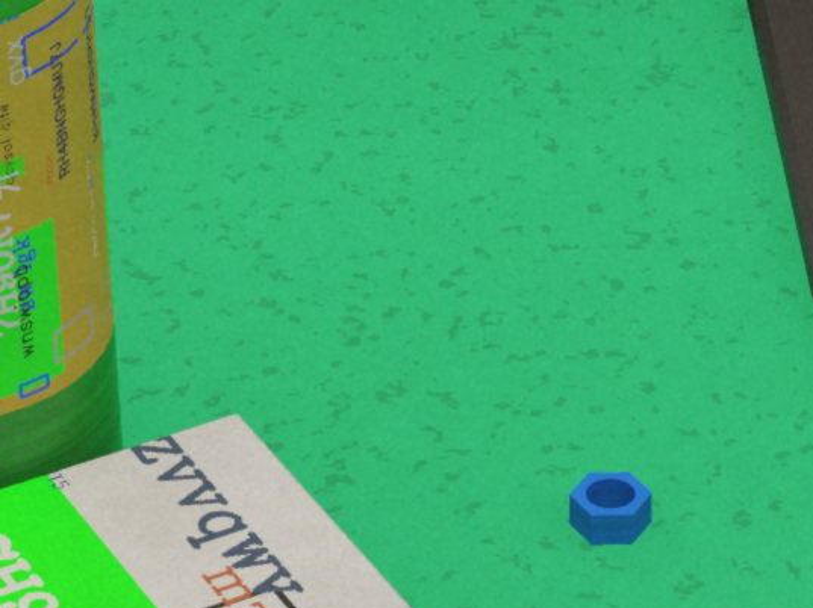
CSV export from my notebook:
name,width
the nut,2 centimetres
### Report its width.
2 centimetres

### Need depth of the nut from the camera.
108.5 centimetres

